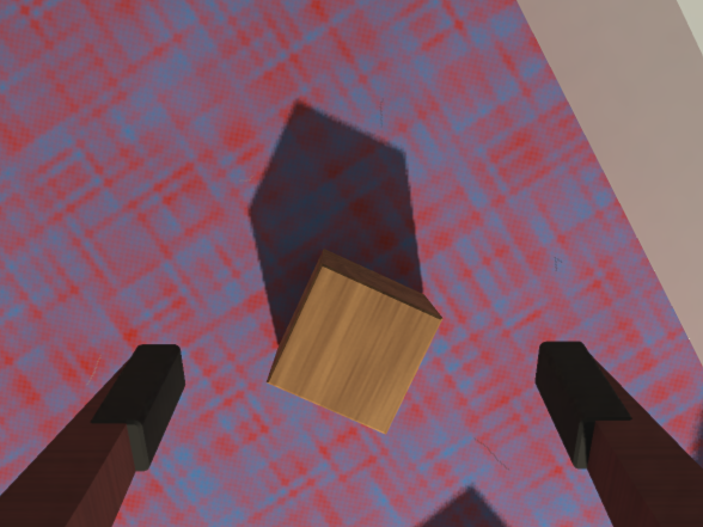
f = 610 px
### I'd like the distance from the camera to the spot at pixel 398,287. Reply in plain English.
Looks like 18.4cm.

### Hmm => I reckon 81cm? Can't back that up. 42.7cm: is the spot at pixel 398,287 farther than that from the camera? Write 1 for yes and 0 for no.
0

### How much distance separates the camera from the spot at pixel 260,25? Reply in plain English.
18.5cm.

